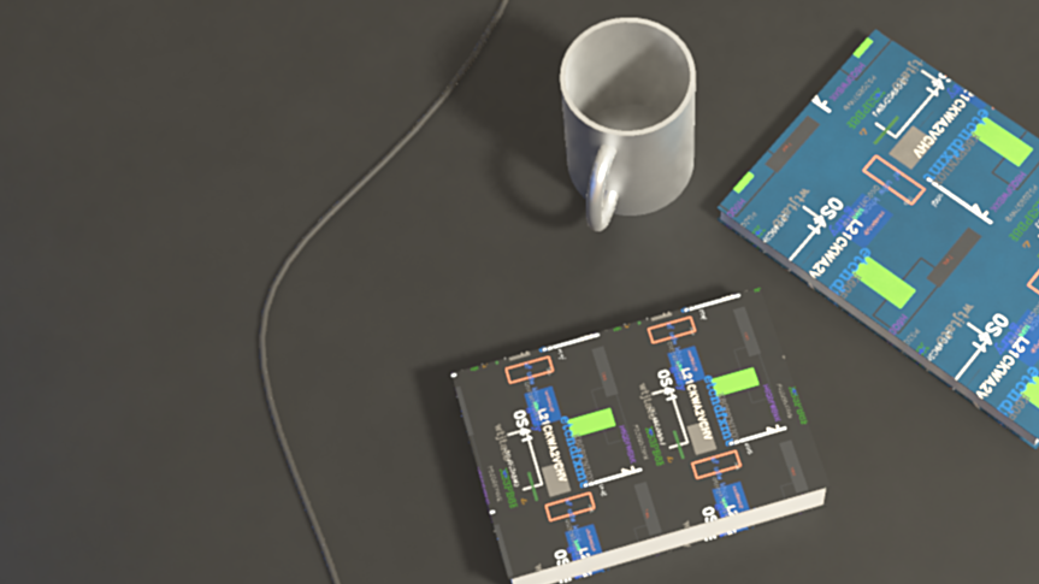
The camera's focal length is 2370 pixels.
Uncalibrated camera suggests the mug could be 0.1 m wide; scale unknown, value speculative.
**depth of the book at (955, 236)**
About 1.5 m from the camera.

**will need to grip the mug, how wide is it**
The mug: about 0.08 m.

